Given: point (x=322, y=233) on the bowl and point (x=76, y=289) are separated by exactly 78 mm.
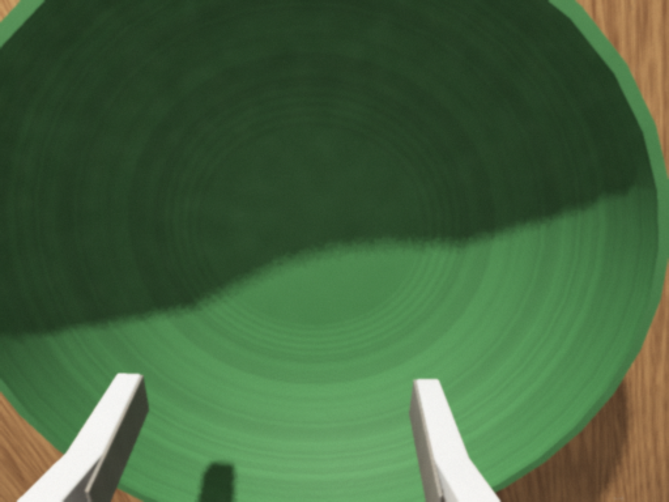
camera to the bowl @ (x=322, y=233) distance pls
169 mm
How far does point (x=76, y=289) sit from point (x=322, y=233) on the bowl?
78 mm
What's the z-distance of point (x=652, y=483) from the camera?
231 mm
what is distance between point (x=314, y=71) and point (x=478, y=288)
88 mm
